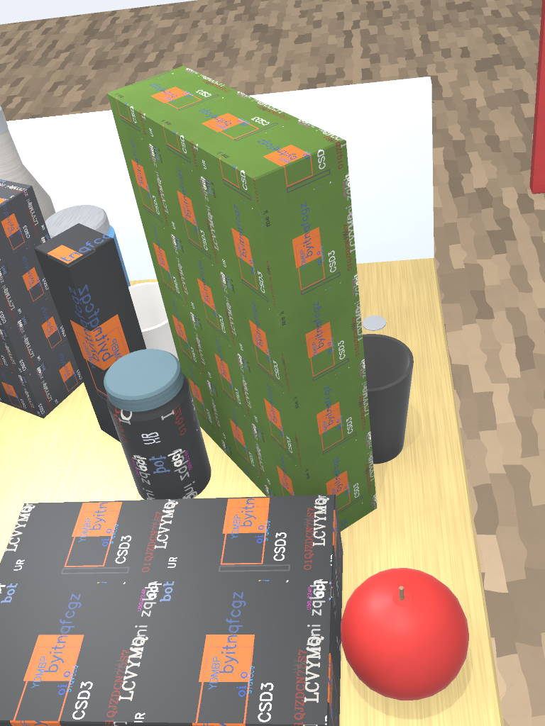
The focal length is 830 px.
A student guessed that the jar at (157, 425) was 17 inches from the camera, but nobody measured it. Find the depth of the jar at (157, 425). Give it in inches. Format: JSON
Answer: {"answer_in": 23}
